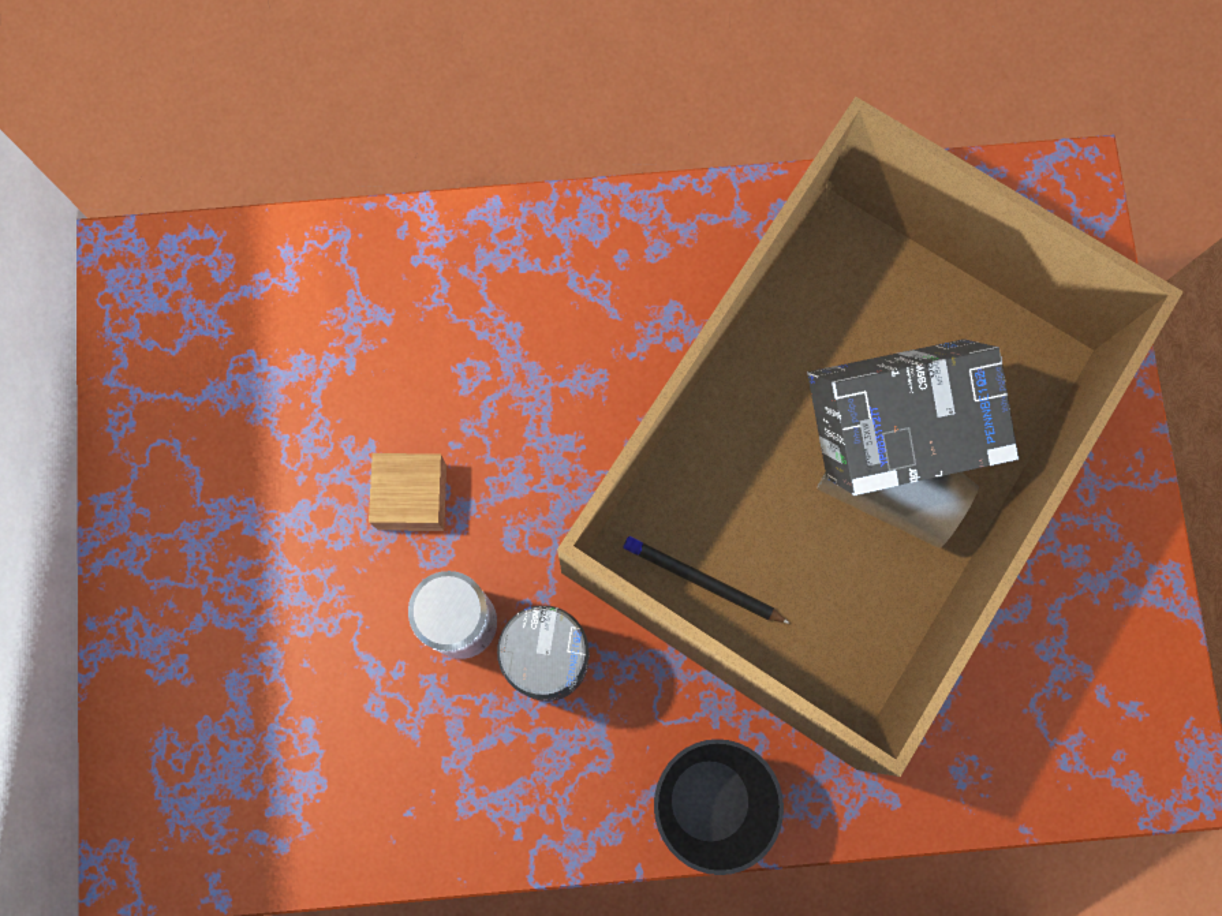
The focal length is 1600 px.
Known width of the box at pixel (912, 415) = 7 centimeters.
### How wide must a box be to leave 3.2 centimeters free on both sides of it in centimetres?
13.4 centimeters

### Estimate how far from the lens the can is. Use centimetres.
about 85.4 centimeters

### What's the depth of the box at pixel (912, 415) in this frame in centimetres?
about 86.6 centimeters

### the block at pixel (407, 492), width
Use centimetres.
about 4.3 centimeters

